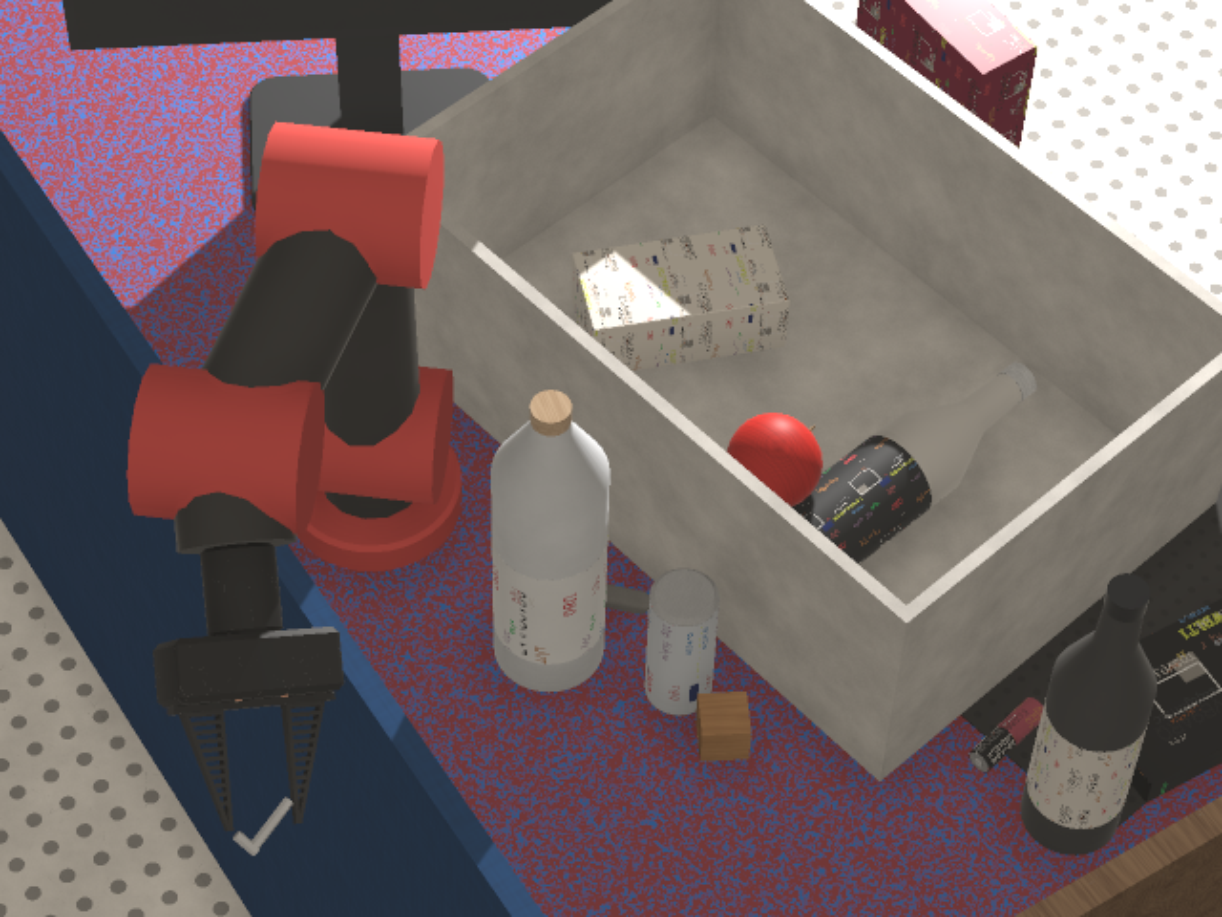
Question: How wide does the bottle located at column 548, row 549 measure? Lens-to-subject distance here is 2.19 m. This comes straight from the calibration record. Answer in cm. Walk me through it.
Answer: Distance = 219.0 cm (your figure)
Endpoints: (493, 540), (606, 540)
Size in pixels = 606 - 493 = 113 px
Focal length ≈ 3150 px
Physical size = distance * size in pixels / focal length = 219.0 * 113 / 3150 = 7.9 cm
